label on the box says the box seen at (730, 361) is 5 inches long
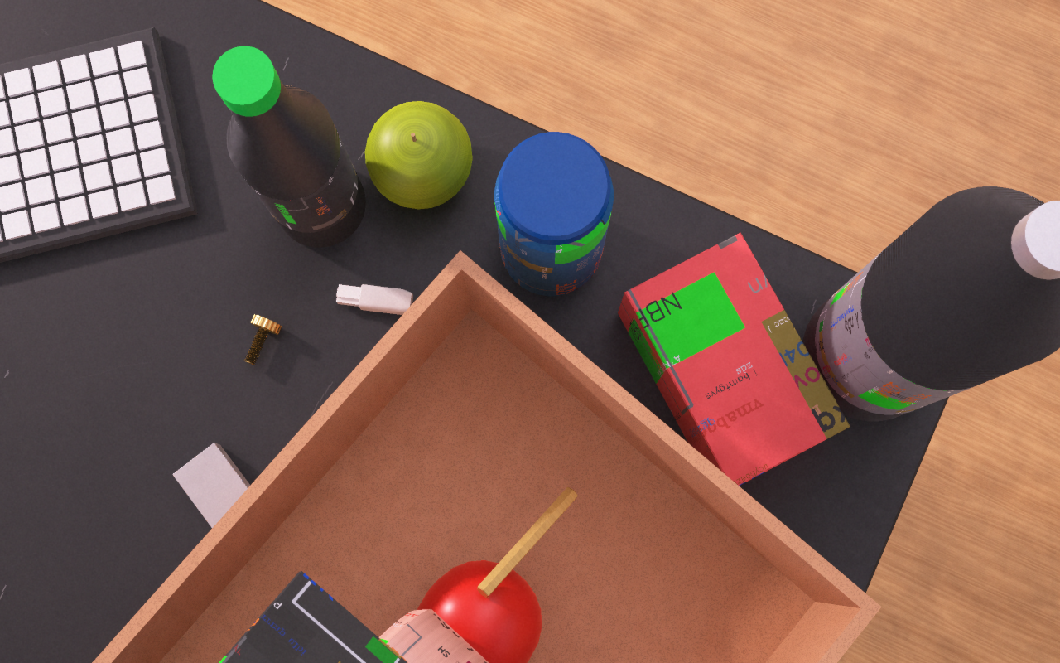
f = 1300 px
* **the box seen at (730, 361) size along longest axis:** 5 inches
